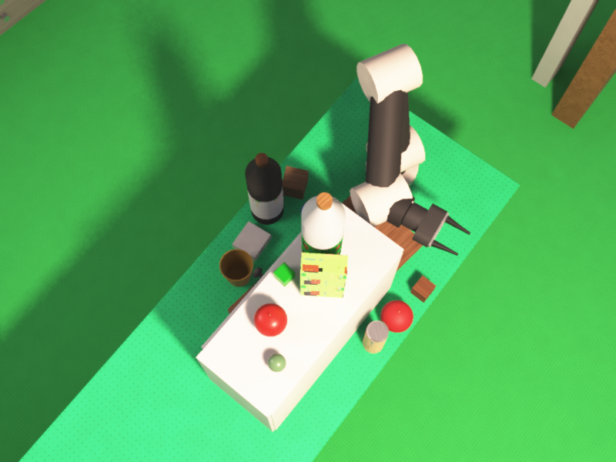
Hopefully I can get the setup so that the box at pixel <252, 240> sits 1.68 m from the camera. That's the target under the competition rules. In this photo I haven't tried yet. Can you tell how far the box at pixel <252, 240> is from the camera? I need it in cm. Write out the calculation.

Actual size ~ 7.4 cm
Endpoints: (240, 233), (263, 248)
Apparent size = sqrt((263 - 240)**2 + (248 - 233)**2) = 27 px
Focal length ~ 780 px
Distance from the camera = focal length * actual size / apparent size = 780 * 7.4 / 27 = 213.8 cm
